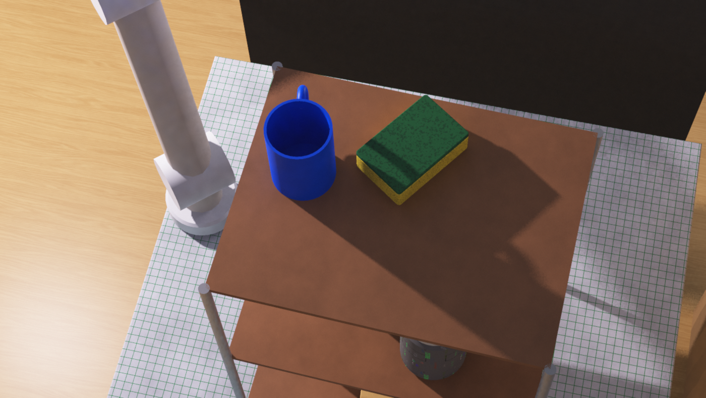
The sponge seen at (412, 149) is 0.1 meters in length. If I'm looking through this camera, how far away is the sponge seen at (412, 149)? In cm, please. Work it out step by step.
Physical span = 10.0 cm, as given
Opposite edges: (373, 182), (450, 116)
Apparent span = √((450 - 373)² + (182 - 116)²) = 101 px
Focal length ≈ 1320 px
Depth = focal length × physical span / apparent span = 1320 × 10.0 / 101 = 130.7 cm
